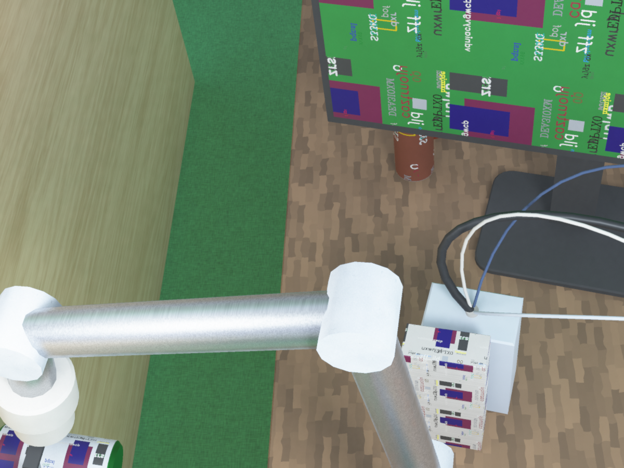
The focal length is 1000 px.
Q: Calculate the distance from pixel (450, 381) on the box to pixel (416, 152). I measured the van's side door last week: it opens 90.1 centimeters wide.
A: Close to 39.9 centimeters.
